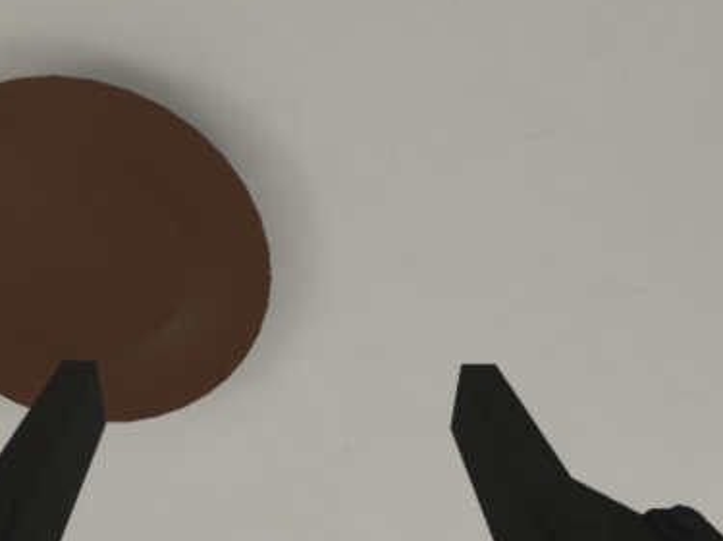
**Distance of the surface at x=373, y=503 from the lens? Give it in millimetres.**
roughly 323 millimetres

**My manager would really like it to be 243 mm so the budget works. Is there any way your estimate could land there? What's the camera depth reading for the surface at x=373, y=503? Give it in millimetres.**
roughly 323 millimetres

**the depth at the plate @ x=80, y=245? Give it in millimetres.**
roughly 236 millimetres

